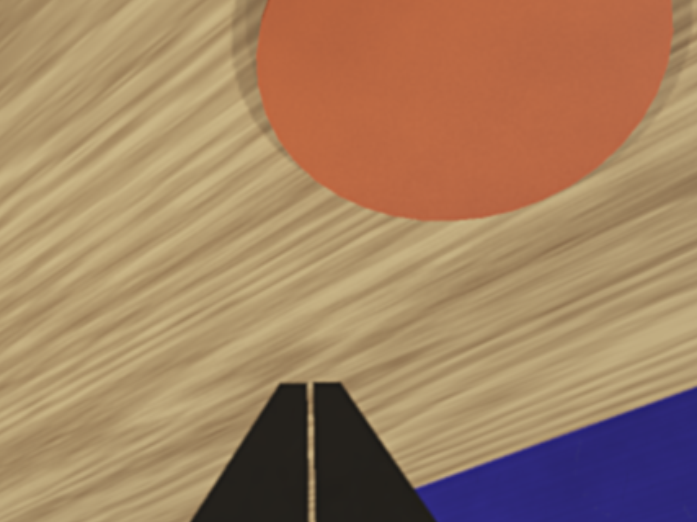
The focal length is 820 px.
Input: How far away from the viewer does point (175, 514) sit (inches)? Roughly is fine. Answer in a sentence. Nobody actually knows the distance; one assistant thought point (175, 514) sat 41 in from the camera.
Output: It's 15 in away.
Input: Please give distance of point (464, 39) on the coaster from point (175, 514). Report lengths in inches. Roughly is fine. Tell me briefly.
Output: Just about 11 in.
